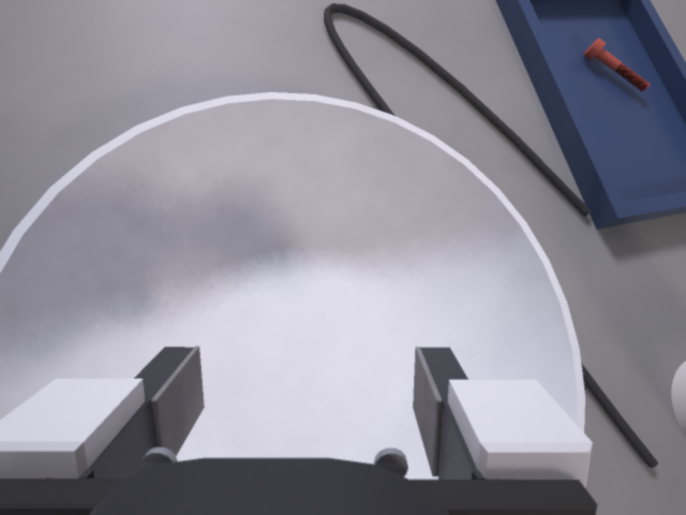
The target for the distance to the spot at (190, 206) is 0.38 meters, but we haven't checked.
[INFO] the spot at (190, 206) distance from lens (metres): 0.16
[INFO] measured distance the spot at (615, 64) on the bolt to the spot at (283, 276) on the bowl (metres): 0.24
